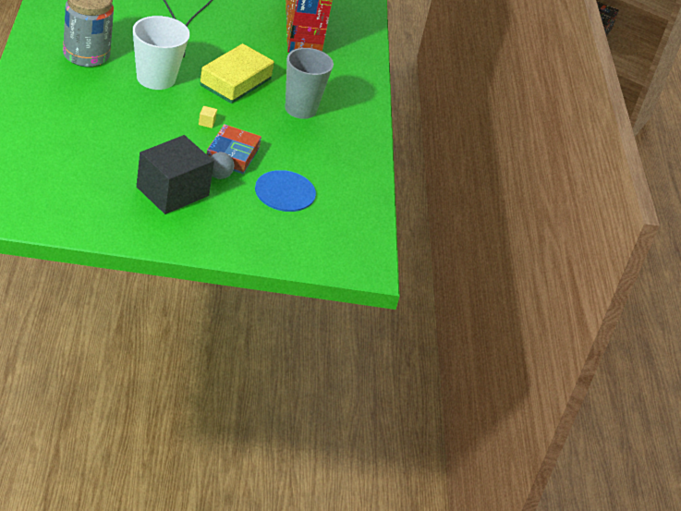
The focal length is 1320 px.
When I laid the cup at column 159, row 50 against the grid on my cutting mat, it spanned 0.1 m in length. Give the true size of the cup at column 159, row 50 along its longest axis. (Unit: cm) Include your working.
Actual size = 10.0 cm (given)
So the length is 10.0 cm.
